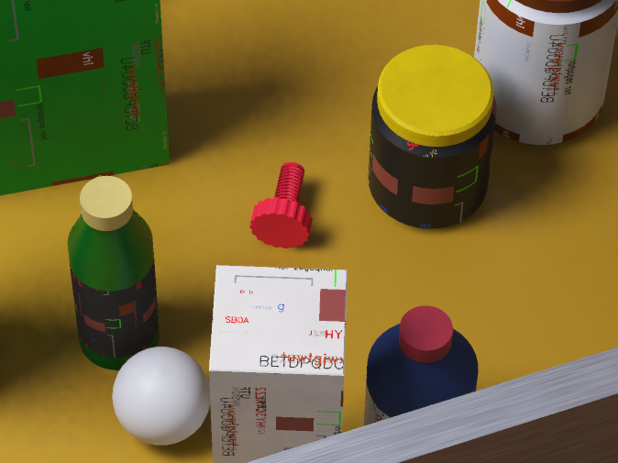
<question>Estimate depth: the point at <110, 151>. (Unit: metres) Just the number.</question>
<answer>1.6</answer>
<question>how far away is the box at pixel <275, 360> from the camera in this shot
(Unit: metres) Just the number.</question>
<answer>1.32</answer>
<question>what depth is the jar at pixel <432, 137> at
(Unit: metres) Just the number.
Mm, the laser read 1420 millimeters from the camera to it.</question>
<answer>1.42</answer>
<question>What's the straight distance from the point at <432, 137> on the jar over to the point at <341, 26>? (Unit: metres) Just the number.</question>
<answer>0.19</answer>
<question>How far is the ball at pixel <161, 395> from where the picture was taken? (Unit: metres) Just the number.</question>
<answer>1.37</answer>
